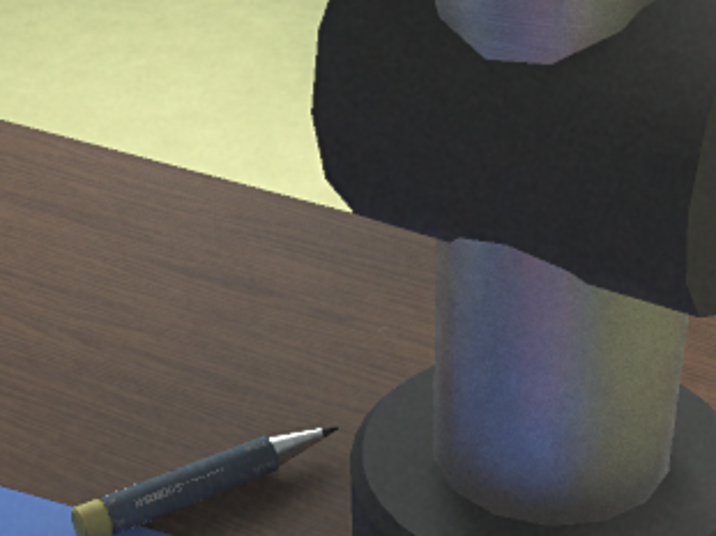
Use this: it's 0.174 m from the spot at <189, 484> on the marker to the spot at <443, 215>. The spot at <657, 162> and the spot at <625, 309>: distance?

0.071 m.

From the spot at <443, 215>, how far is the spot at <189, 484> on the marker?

0.174 m.

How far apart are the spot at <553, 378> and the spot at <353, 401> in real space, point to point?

0.178 m.

